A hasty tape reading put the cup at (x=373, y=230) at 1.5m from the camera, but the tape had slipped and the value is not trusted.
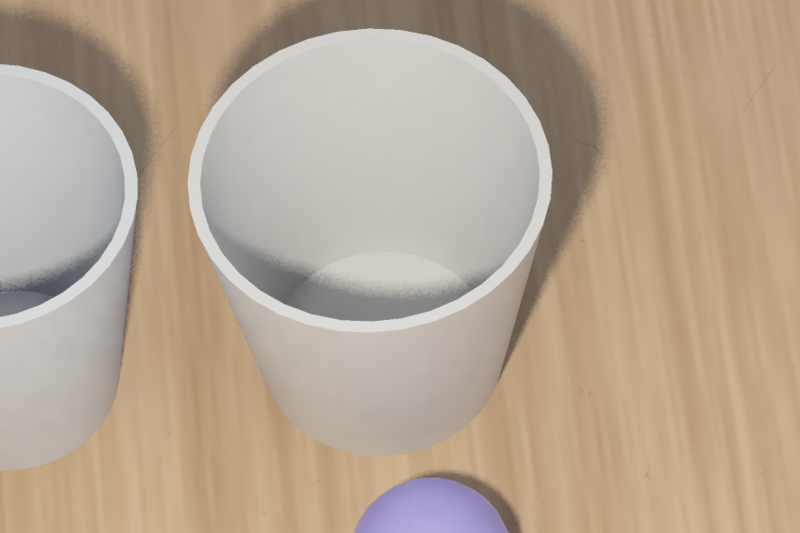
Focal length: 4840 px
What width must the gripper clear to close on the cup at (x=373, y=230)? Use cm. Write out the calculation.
Distance from the camera ≈ 116.2 cm
Endpoints: (187, 186), (525, 283)
Span in pixels = √((525 - 187)² + (283 - 186)²) = 352 px
Physical span = distance from the camera × span in pixels / focal length = 116.2 × 352 / 4840 = 8.5 cm
